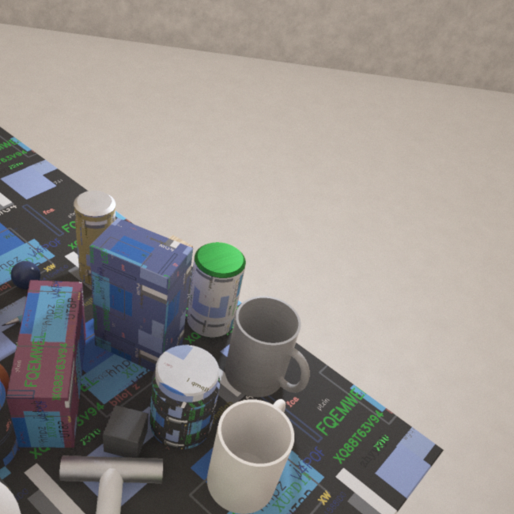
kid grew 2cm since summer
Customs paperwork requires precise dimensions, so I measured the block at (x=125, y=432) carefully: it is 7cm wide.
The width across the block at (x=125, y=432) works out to 7cm.
